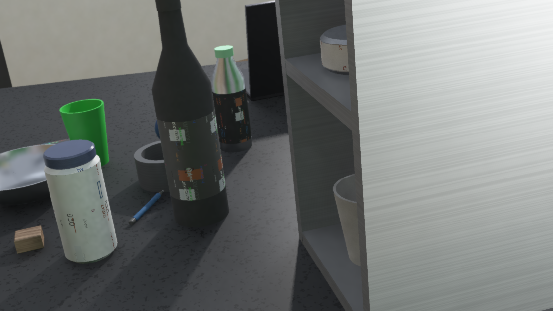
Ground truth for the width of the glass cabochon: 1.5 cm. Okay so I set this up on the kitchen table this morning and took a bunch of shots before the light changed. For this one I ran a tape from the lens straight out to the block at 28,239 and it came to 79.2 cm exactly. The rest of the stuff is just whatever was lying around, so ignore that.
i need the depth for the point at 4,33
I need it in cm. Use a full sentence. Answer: Seen from the camera, the point at 4,33 lies at a depth of 315 cm.
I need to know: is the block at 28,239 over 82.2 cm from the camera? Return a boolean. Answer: False
